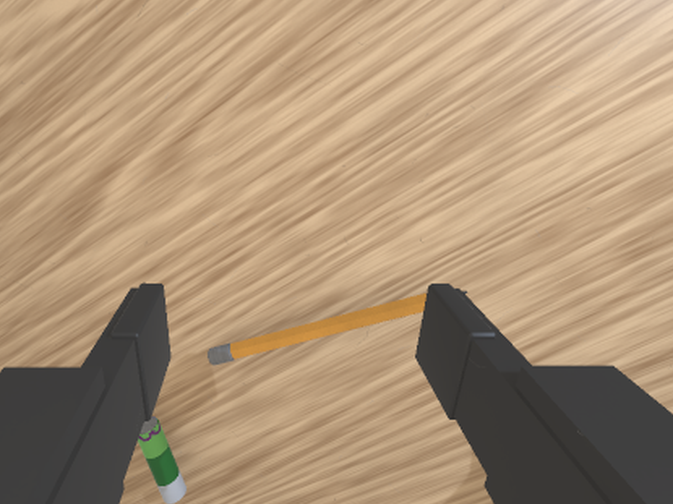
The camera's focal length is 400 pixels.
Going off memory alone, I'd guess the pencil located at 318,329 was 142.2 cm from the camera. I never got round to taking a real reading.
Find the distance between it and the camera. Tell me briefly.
Roughly 19.9 cm from the viewpoint.

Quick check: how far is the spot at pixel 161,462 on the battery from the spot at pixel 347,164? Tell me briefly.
It comes to 19.3 cm.

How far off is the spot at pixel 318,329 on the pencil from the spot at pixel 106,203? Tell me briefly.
About 12.3 cm apart.

